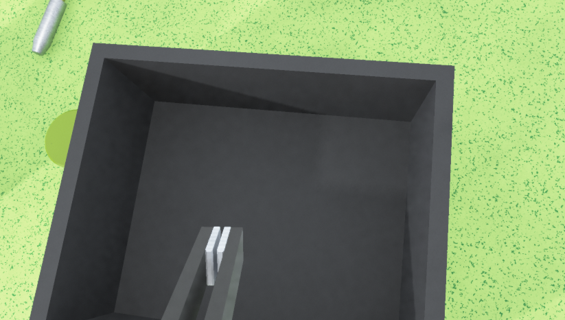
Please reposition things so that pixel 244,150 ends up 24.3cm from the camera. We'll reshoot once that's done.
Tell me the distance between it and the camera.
About 22.8cm
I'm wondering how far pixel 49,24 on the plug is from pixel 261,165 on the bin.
About 15.5cm
